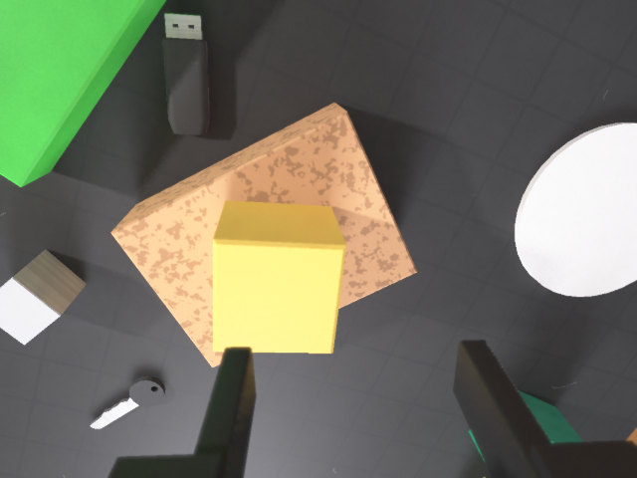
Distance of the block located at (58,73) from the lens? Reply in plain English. About 159 millimeters from the camera.
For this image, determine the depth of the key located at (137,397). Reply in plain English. 248 millimeters, roughly.
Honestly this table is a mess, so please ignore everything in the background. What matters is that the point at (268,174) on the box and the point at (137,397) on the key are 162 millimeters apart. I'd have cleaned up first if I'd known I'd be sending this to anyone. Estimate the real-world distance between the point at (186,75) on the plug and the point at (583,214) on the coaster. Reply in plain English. 209 millimeters
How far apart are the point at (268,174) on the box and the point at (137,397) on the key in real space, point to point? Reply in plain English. I get 162 millimeters.
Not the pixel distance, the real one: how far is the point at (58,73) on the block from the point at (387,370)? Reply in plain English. Straight line: 222 millimeters.
